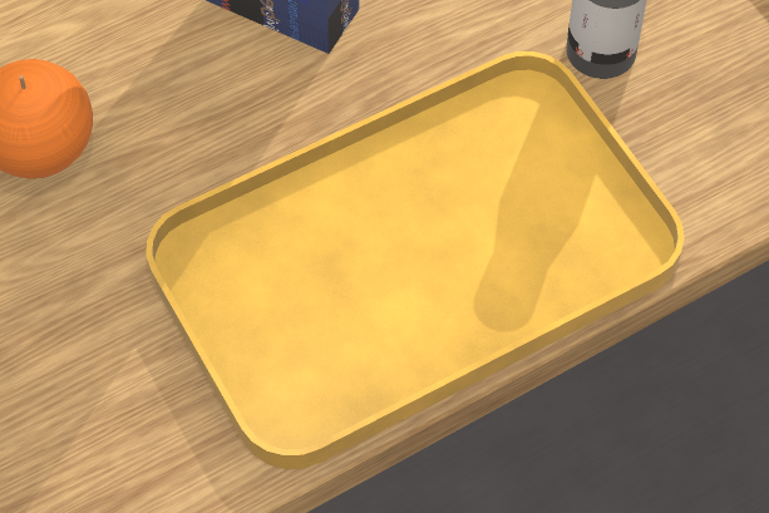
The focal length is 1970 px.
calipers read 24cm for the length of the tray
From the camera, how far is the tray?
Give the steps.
Real size ≈ 24.0 cm (your figure)
Edges: (197, 361), (623, 141)
Size in pixels = √((623 - 197)² + (361 - 141)²) = 479 px
Depth = focal length × real size / size in pixels = 1970 × 24.0 / 479 = 98.7 cm
